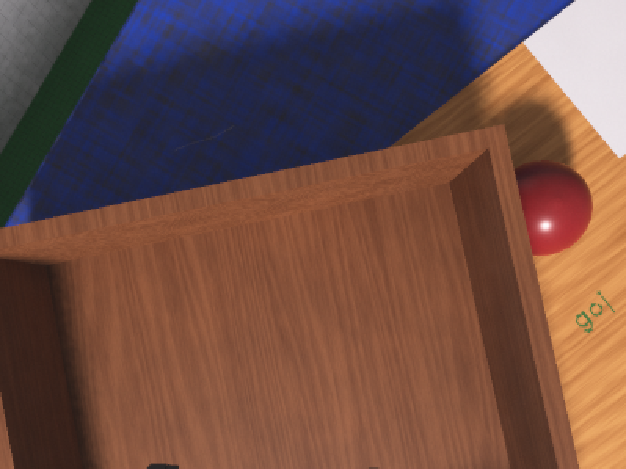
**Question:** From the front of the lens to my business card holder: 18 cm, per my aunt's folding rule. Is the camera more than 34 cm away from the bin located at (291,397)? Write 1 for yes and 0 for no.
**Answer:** 0

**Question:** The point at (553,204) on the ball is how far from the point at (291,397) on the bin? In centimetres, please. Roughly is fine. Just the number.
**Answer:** 14

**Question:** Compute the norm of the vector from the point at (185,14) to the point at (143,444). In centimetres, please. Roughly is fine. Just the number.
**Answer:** 20

